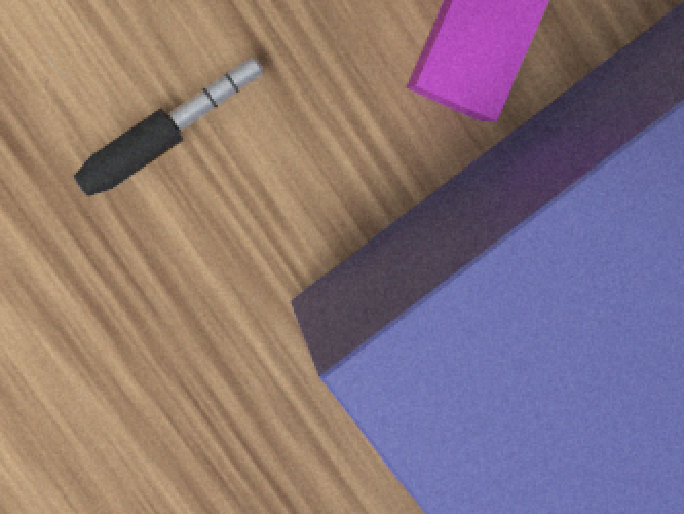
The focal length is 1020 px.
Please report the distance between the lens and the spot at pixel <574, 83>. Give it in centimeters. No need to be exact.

roughly 30 cm

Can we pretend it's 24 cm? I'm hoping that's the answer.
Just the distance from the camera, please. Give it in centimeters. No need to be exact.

roughly 30 cm

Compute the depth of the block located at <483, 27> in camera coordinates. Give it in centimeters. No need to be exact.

roughly 28 cm

